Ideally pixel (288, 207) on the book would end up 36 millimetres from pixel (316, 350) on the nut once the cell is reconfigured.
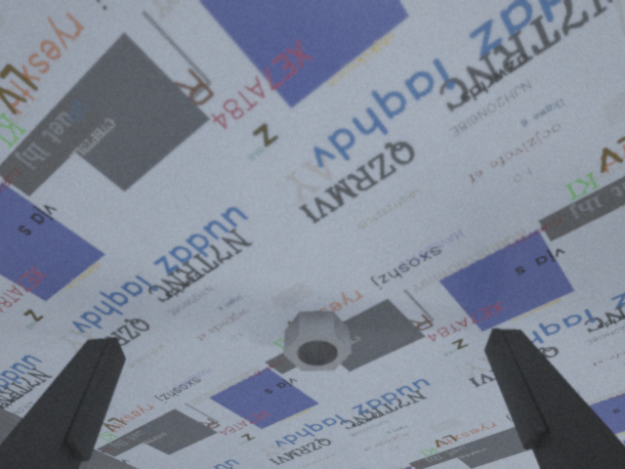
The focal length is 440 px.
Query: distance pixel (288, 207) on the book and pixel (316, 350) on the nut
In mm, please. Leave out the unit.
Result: 39
